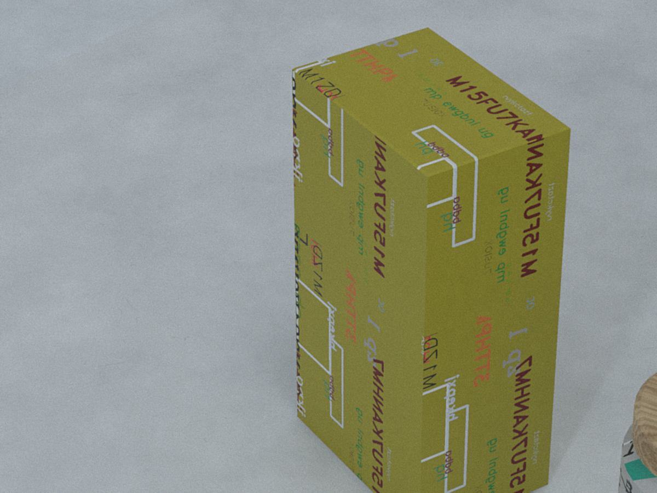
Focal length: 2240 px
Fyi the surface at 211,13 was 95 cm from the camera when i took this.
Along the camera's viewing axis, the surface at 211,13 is 95 cm out.
